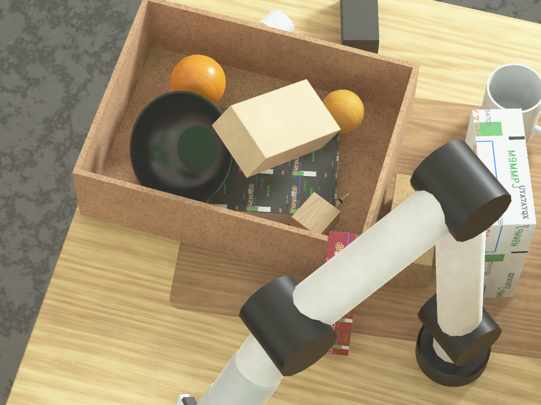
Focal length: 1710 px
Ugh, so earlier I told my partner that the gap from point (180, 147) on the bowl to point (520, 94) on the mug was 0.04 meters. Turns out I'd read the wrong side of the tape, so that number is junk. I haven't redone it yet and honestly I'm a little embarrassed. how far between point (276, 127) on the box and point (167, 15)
0.29 meters.

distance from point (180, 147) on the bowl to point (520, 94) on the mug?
0.49 meters.

